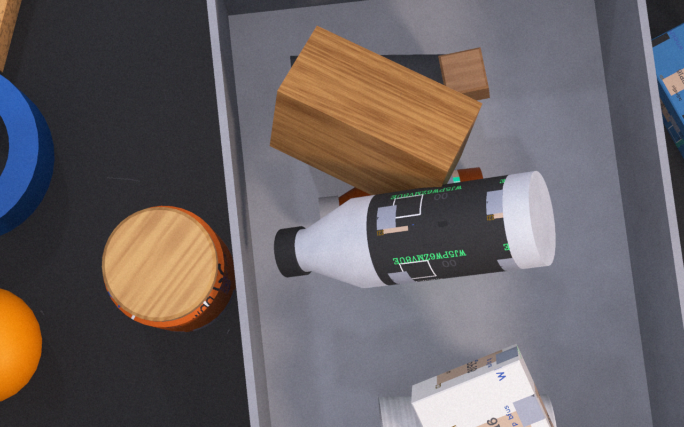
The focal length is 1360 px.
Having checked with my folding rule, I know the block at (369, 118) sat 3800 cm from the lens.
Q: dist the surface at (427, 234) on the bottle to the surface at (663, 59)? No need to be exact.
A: 23 cm.
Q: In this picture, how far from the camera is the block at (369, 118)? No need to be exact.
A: That 3800 cm doesn't fit this picture. I'd estimate 77 cm.
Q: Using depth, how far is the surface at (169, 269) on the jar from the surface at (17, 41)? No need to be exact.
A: 24 cm.
